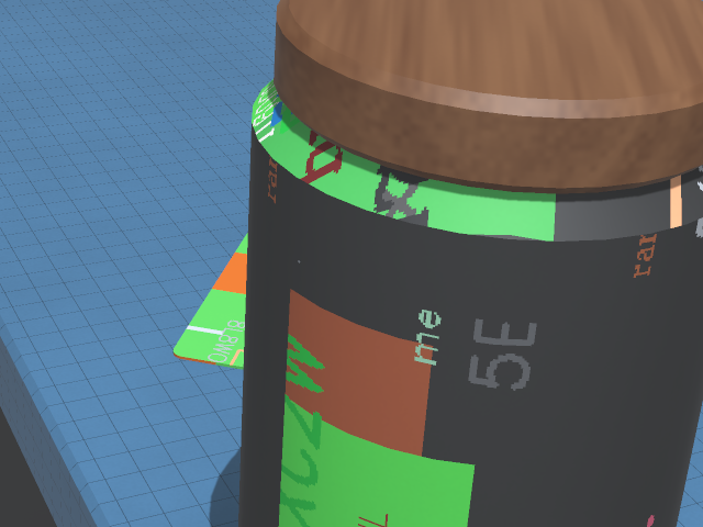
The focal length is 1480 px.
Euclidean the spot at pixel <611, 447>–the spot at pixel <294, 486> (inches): 2.2
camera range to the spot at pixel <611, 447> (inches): 9.4
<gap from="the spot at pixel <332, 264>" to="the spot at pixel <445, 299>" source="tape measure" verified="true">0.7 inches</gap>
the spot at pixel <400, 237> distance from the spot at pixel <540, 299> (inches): 0.8
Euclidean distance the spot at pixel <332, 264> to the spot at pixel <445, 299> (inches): 0.7
